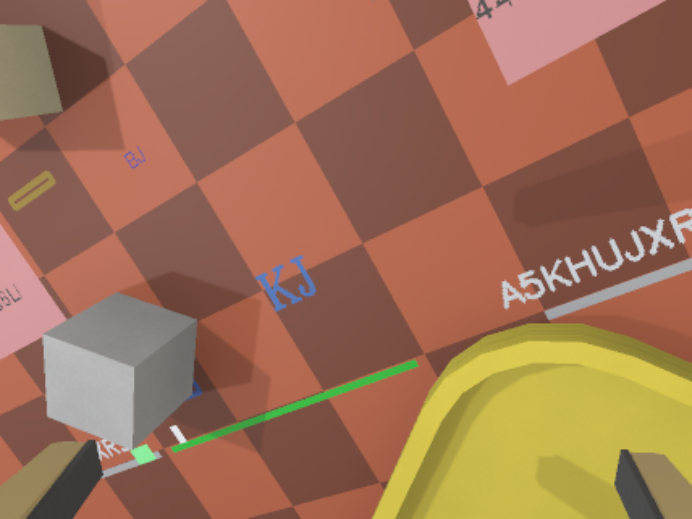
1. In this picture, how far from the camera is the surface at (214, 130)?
20 centimeters.
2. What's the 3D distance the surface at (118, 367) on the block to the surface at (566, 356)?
14 centimeters.
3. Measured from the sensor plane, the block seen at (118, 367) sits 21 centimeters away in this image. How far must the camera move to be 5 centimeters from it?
16 centimeters.
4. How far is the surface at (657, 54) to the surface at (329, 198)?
11 centimeters.
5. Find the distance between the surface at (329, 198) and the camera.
20 centimeters.
